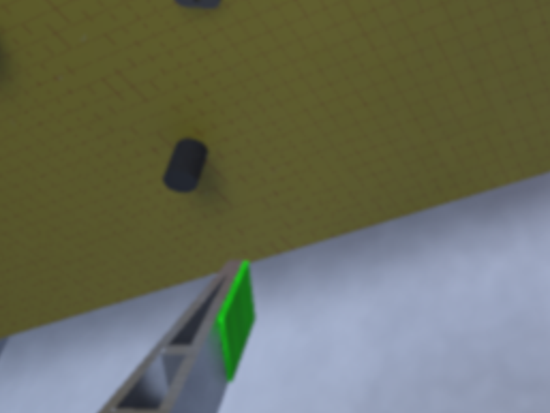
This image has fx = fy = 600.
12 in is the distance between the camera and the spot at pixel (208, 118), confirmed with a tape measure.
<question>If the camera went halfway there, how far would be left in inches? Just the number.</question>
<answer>6</answer>
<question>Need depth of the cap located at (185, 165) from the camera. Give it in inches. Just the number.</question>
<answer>12</answer>
